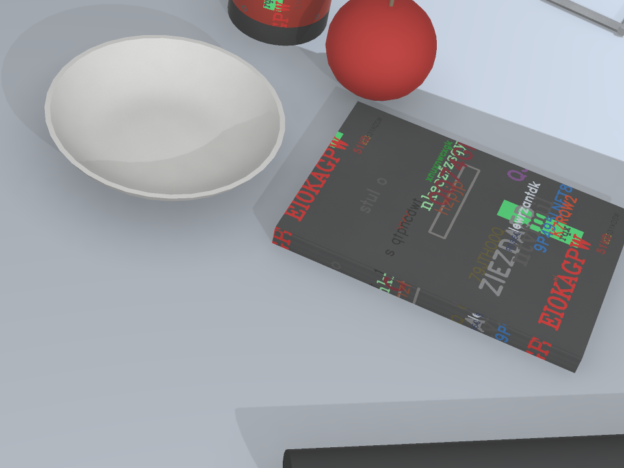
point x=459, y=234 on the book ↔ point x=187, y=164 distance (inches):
6.3
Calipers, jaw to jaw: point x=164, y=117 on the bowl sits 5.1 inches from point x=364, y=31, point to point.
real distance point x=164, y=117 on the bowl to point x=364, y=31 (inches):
5.1
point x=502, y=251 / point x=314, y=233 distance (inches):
4.2
